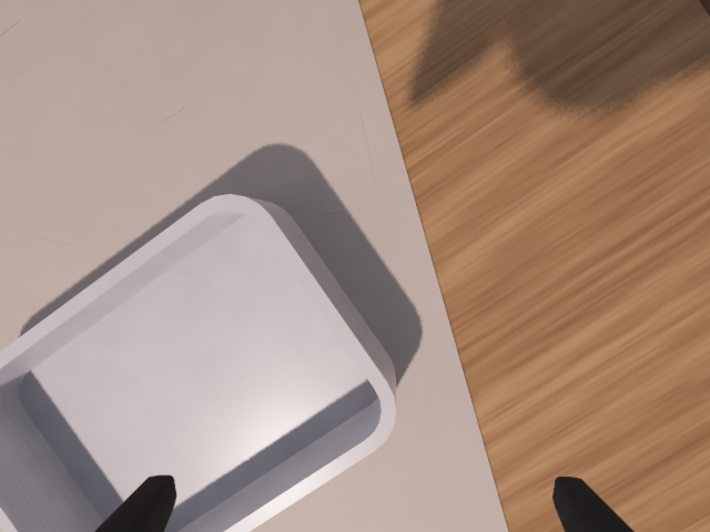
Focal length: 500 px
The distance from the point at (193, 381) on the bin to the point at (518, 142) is 23 centimeters.
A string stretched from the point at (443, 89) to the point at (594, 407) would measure 20 centimeters.
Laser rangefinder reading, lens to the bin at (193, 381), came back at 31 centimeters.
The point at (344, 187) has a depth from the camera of 30 centimeters.
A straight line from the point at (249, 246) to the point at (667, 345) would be 25 centimeters long.
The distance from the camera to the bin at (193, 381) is 31 centimeters.
